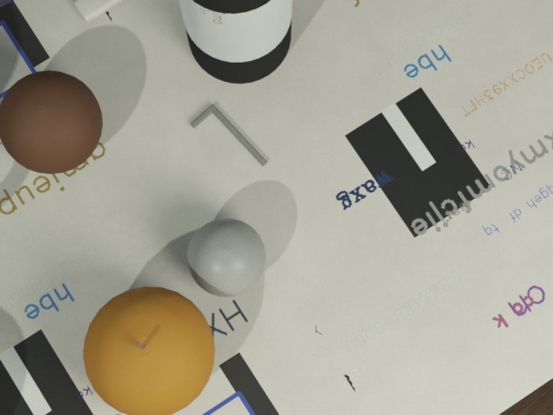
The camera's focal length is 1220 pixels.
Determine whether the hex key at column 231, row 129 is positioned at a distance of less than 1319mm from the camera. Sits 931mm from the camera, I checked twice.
yes
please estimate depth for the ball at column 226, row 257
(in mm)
859mm
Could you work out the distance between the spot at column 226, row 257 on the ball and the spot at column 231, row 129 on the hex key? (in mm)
119mm
